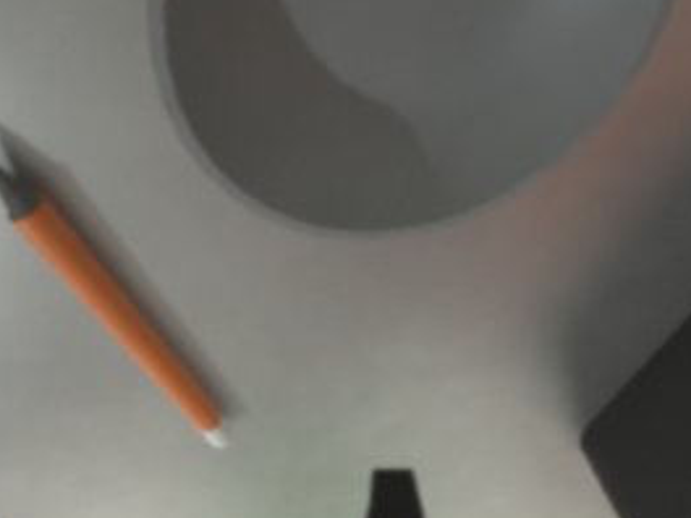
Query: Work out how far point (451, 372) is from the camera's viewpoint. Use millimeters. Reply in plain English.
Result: Maybe 272 mm.
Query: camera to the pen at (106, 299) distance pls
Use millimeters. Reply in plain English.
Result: 186 mm.
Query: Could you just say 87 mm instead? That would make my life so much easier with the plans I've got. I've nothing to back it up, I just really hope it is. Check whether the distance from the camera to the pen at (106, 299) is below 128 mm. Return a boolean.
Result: False
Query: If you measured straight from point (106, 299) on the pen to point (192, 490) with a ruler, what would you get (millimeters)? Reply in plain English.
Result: I get 141 mm.
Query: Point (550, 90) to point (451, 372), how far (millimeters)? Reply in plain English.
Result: Looks like 137 mm.
